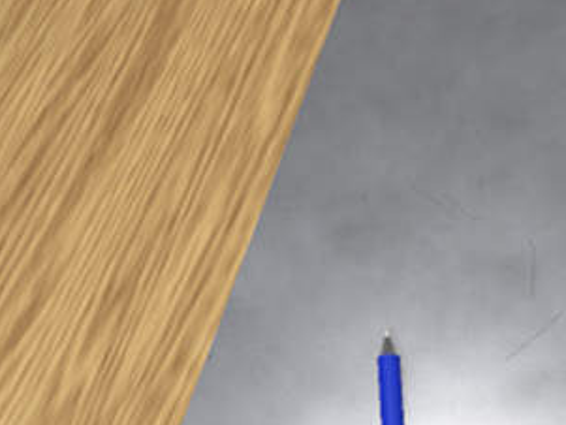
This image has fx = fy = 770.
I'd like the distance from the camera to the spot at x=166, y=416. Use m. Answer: Approx. 0.295 m.
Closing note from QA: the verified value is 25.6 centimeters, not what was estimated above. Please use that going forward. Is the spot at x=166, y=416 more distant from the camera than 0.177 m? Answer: Yes.
